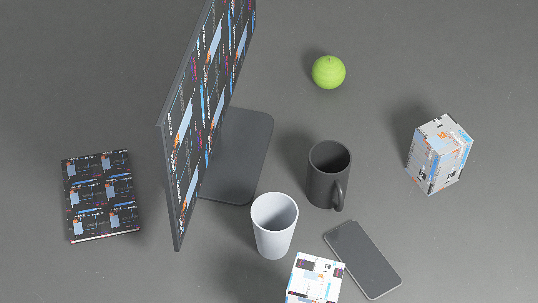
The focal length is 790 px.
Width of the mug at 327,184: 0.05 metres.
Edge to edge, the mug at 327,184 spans 0.05 metres.
